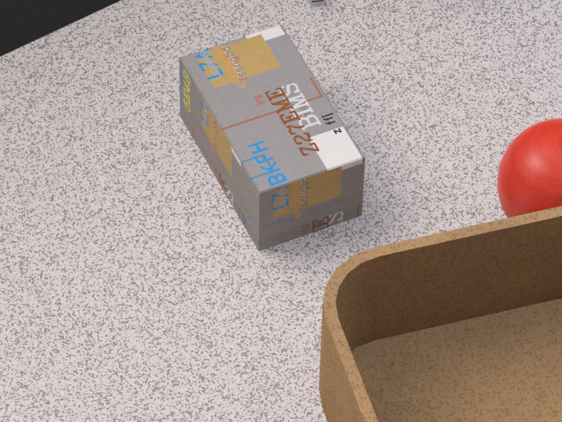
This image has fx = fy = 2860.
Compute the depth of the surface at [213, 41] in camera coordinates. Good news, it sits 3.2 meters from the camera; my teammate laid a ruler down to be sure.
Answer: 3.2 meters.
